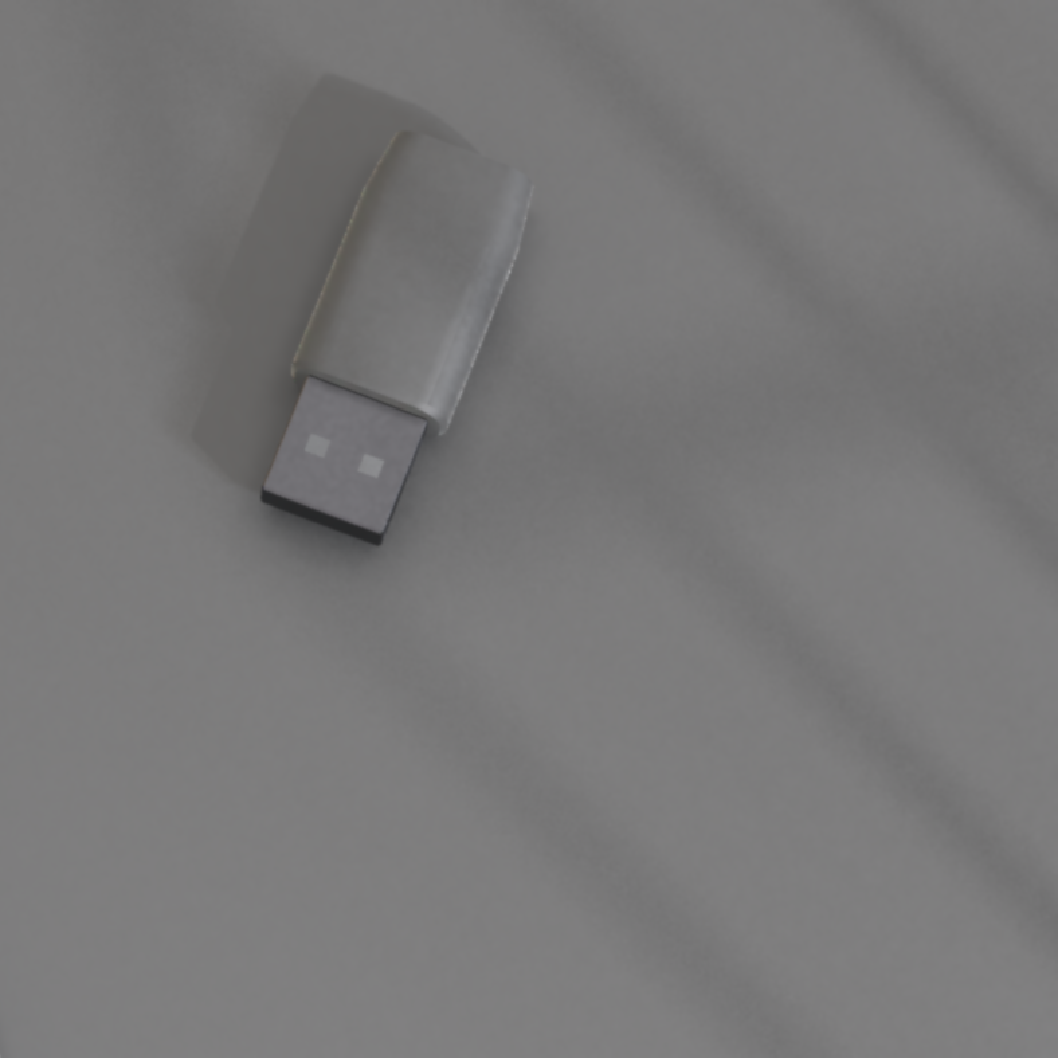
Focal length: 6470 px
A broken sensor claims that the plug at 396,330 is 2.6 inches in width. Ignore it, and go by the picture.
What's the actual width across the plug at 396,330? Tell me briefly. Something like 0.6 inches.
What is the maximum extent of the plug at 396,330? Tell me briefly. Approximately 1.5 inches.
